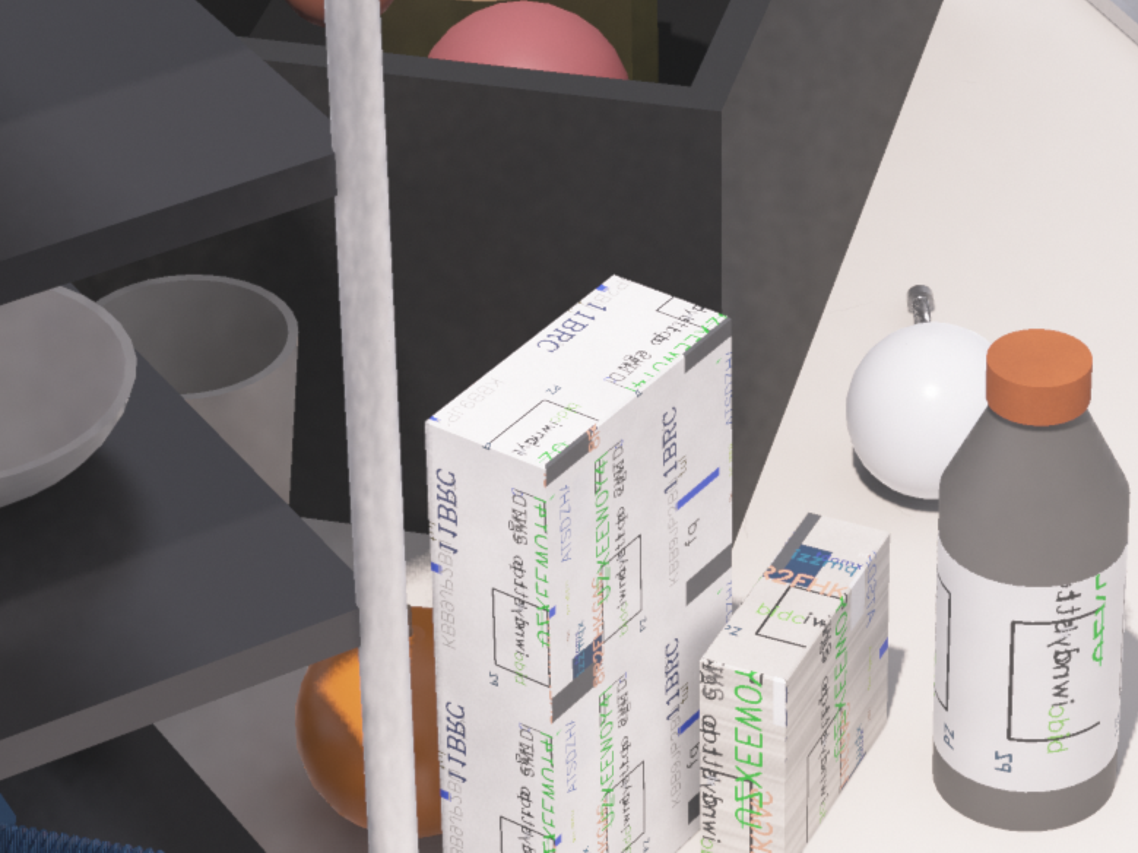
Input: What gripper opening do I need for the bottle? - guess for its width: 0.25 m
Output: The width of the bottle is 0.05 m.
